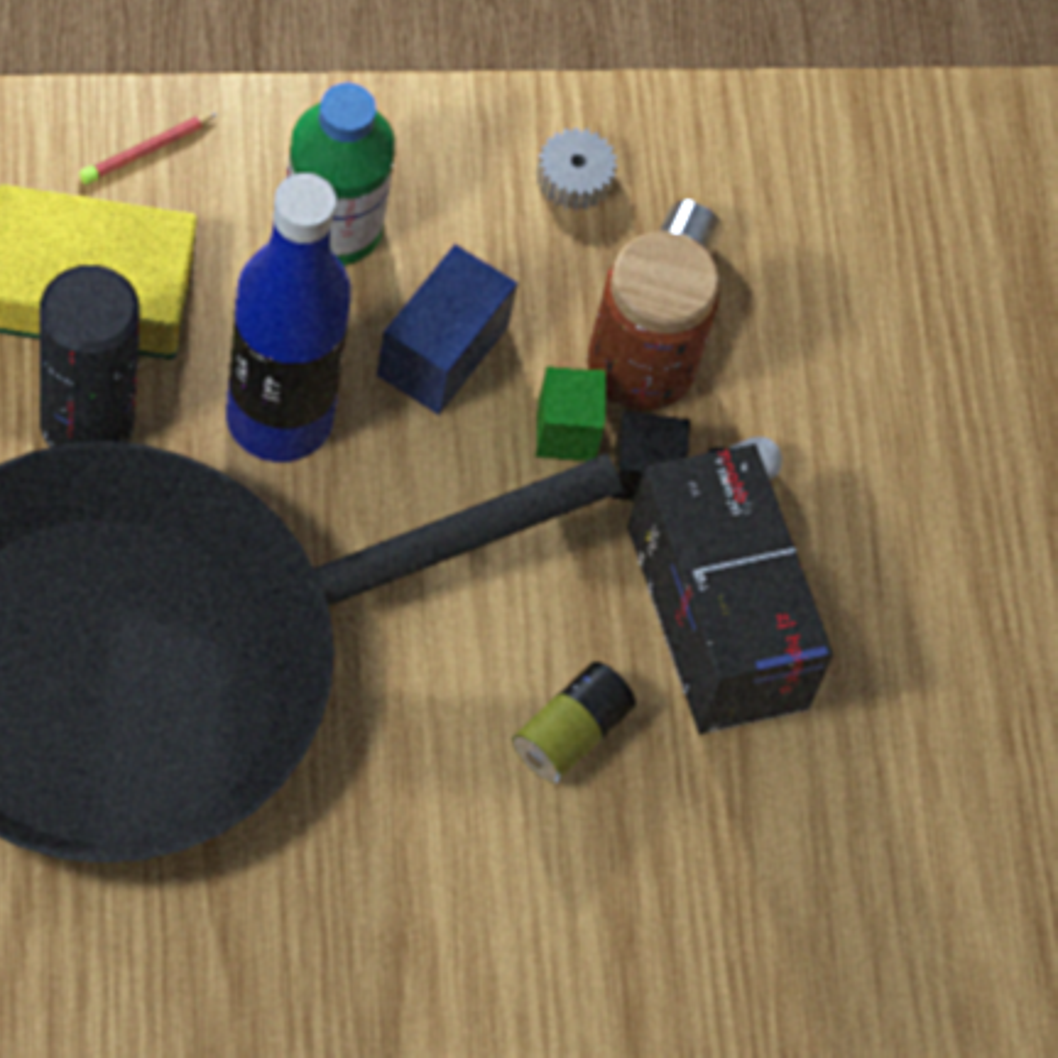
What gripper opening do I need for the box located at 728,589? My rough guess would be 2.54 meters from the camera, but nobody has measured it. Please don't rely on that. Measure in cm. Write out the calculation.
Depth ≈ 202.1 cm
Edge pixels: (658, 612), (799, 563)
Span in the image = sqrt((799 - 658)^2 + (612 - 563)^2) = 149 px
Focal length ≈ 3860 px
Physical span = depth * span in the image / focal length = 202.1 * 149 / 3860 = 7.8 cm
